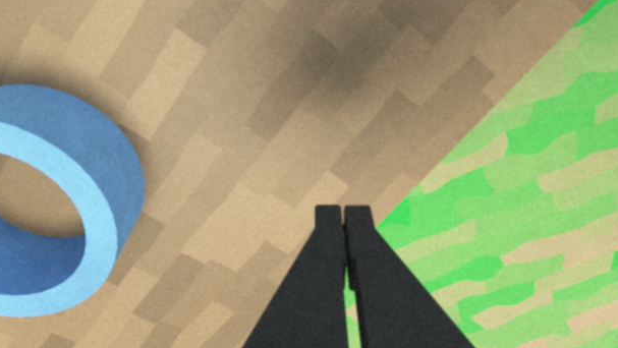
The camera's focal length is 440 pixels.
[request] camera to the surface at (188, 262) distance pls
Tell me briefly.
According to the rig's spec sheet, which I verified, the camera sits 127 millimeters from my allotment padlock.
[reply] The surface at (188, 262) has a depth from the camera of 262 millimeters.
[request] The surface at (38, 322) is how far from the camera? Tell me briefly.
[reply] The surface at (38, 322) has a depth from the camera of 274 millimeters.
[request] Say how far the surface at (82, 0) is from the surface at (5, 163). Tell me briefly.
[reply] Measured in 3D, the distance from the surface at (82, 0) to the surface at (5, 163) is 97 millimeters.
